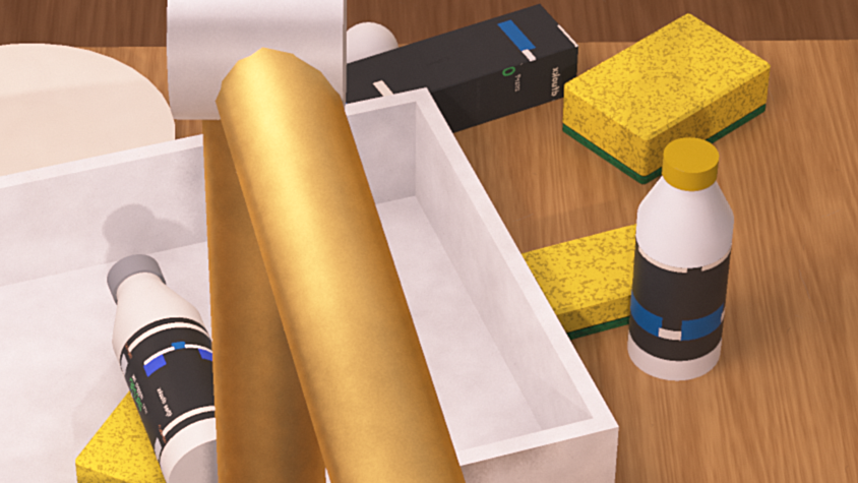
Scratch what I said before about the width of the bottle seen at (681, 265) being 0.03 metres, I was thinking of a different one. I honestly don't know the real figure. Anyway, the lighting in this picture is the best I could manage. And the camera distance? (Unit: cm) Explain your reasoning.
Real size ≈ 5.2 cm
Edge pixels: (635, 254), (729, 263)
Apparent size = √((729 - 635)² + (263 - 254)²) = 94 px
Focal length ≈ 3010 px
Distance from the camera = focal length · real size / apparent size = 3010 · 5.2 / 94 = 166.5 cm
